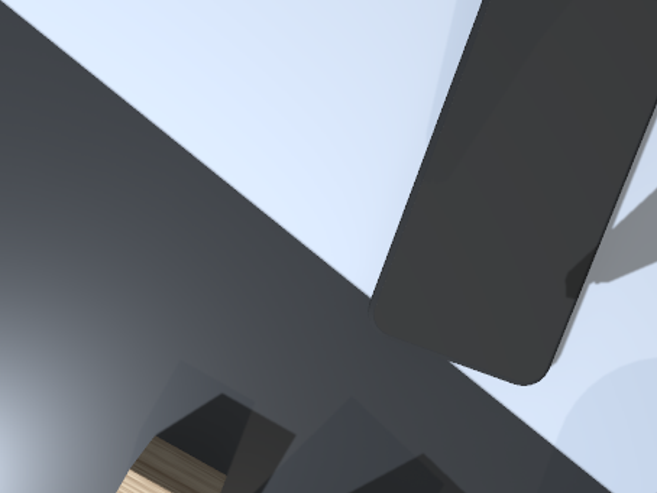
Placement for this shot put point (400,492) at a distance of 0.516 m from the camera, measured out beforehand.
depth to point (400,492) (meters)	0.516
